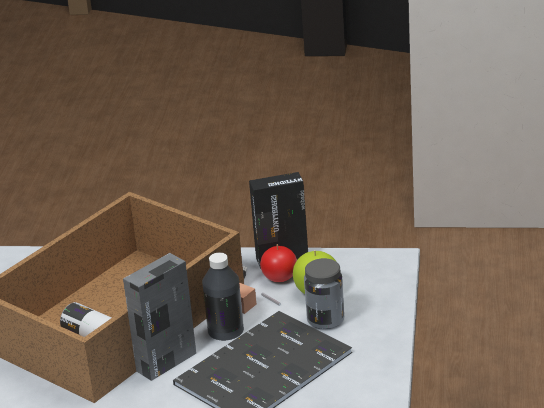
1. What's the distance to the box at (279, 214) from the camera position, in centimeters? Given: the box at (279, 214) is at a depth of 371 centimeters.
371
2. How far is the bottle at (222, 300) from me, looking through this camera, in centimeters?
347
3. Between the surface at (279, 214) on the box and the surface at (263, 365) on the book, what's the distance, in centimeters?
45
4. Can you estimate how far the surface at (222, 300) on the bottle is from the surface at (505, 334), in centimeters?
205
